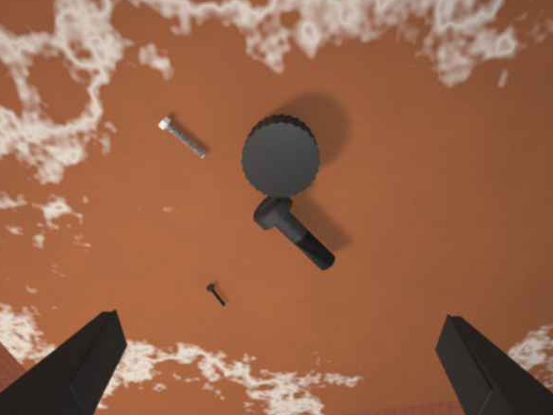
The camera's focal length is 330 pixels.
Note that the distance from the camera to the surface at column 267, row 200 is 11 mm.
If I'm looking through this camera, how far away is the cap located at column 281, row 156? 208 mm from the camera.
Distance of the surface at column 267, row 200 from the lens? I think there's been a mix-up: it looks like 241 mm, not 11 mm.
